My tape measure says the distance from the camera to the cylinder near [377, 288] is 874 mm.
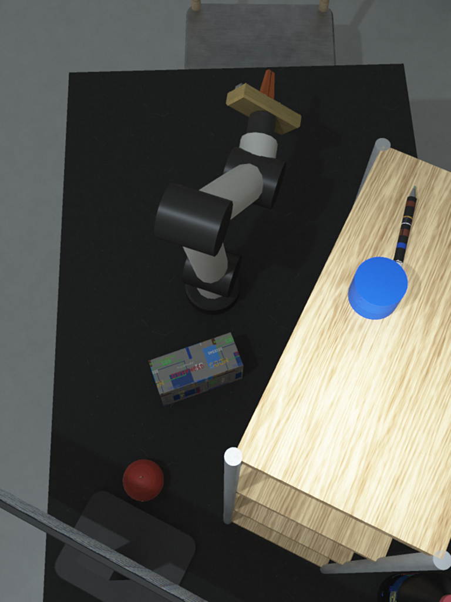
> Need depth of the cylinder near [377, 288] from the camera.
874 mm
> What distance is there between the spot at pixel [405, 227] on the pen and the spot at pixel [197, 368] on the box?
around 940 mm
